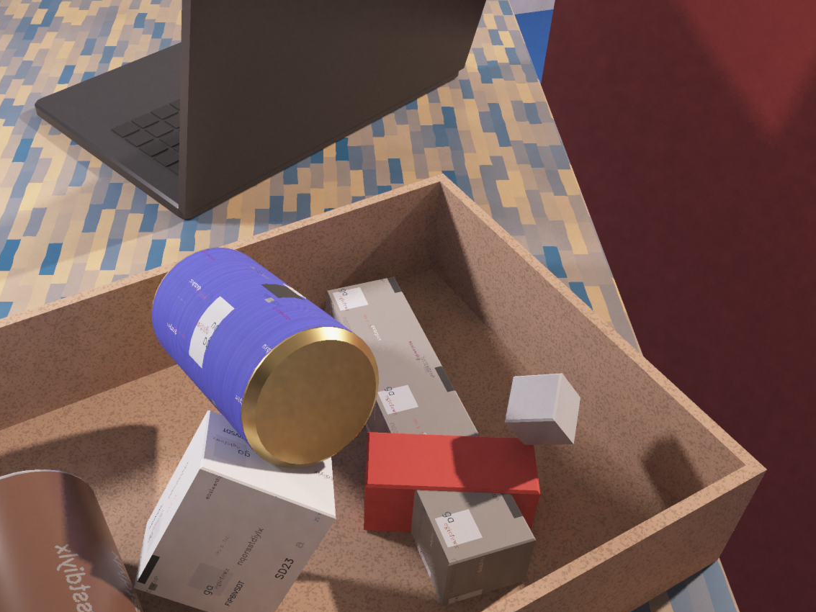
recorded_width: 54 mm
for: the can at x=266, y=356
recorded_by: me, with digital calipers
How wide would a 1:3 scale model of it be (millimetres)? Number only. 18
